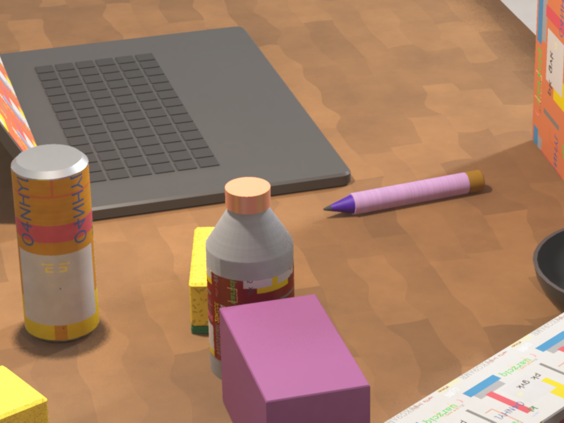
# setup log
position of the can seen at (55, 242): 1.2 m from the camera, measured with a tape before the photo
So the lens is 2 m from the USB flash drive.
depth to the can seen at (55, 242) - 1.2 m.
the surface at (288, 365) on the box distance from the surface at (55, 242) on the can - 0.2 m.
